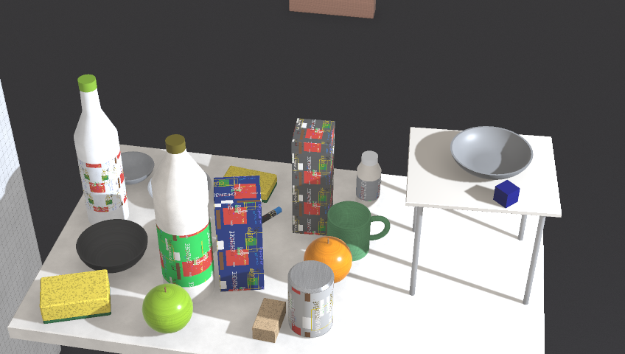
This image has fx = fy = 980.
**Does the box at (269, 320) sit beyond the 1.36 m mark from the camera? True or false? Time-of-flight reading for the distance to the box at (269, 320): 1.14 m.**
false

